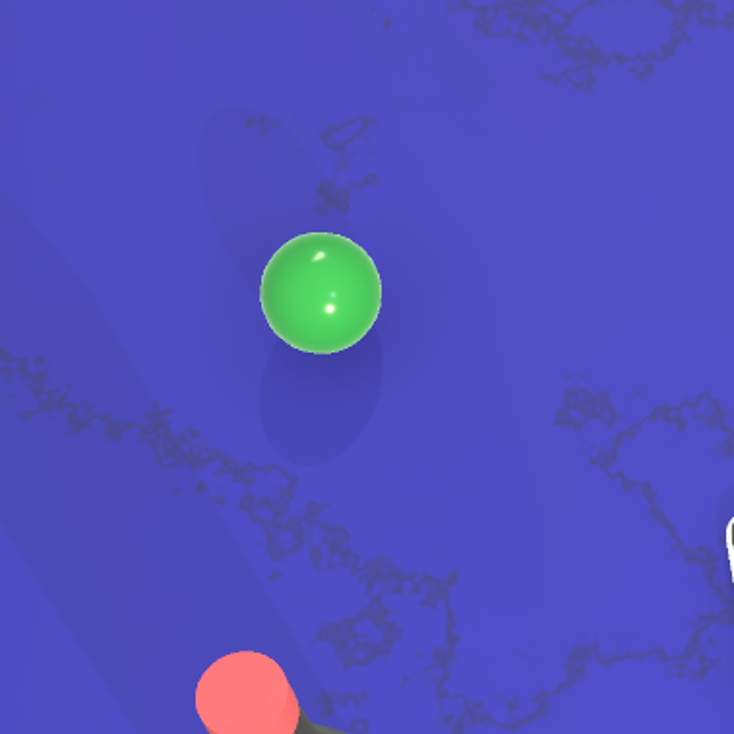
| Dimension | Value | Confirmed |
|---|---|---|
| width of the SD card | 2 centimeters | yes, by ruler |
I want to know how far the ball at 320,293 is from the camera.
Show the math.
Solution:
Real size ≈ 4.4 cm
Endpoints: (278, 250), (363, 335)
Size in the image = sqrt((363 - 278)^2 + (335 - 250)^2) = 120 px
Focal length ≈ 5480 px
Depth = focal length * real size / size in the image = 5480 * 4.4 / 120 = 200.9 cm
